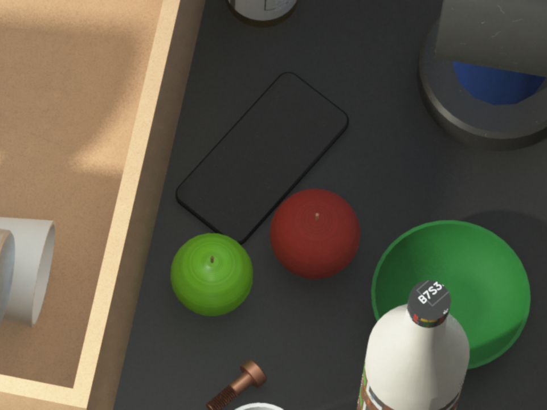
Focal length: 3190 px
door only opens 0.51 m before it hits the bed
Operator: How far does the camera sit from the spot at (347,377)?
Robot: About 2.6 m.
